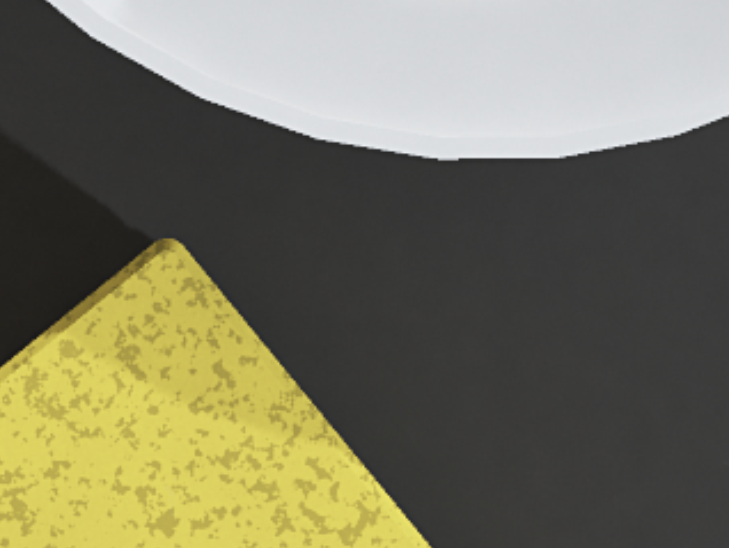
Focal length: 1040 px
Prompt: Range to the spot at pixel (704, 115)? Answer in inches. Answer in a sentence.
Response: The range from the camera to the spot at pixel (704, 115) is 6 inches.

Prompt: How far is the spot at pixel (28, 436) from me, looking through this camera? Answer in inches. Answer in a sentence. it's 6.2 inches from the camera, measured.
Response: In camera coordinates, the spot at pixel (28, 436) has a depth of 6.2 inches.

